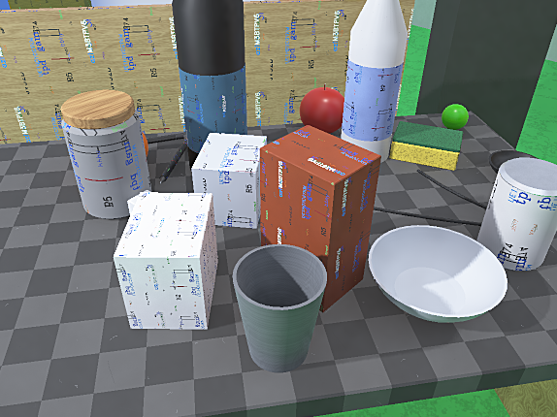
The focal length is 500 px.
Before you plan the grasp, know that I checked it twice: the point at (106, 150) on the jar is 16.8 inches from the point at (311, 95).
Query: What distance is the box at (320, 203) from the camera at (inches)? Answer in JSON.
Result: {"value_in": 20.8}
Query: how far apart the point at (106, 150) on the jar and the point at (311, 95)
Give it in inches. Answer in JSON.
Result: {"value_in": 16.8}
